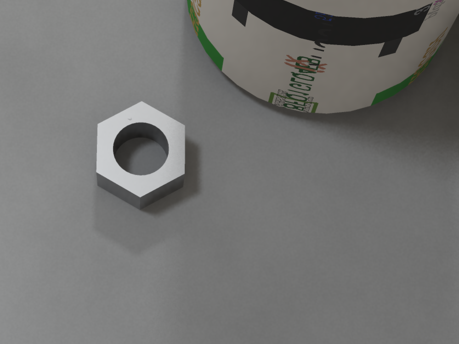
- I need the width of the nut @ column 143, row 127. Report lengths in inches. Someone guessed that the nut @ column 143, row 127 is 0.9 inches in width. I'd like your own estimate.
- 1 inch
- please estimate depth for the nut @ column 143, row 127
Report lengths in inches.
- 15.7 inches
